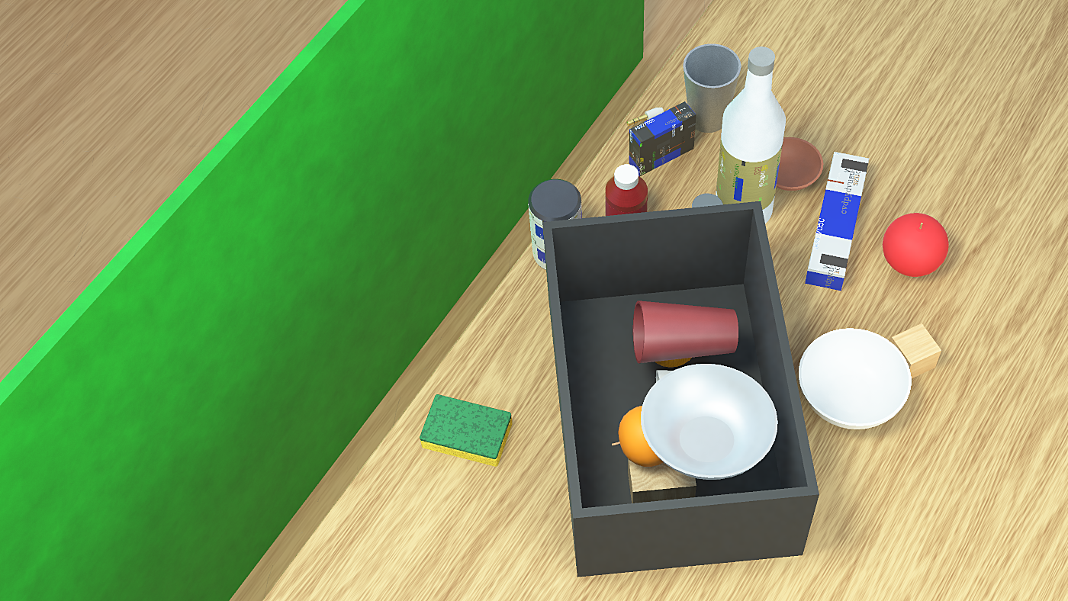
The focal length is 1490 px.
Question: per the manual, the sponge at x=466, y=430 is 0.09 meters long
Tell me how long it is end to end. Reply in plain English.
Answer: From what you told me, 0.09 meters.

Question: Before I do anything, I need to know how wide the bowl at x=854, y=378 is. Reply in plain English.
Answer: 0.11 meters wide.

